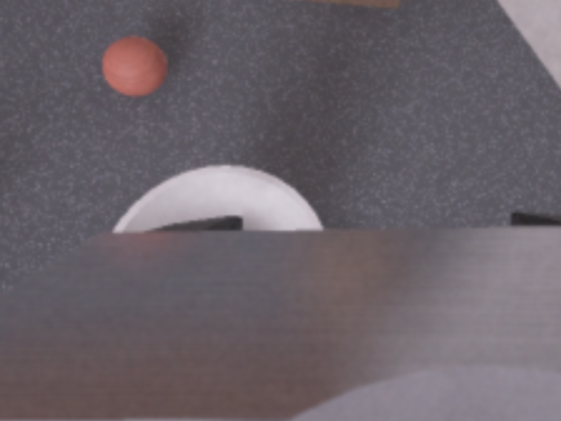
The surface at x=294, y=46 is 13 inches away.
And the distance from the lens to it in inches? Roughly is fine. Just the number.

13

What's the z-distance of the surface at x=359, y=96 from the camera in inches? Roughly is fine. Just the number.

12

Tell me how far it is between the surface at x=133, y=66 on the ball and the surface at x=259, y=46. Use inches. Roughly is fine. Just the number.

4

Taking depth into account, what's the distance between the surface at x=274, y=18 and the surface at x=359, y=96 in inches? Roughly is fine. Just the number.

4

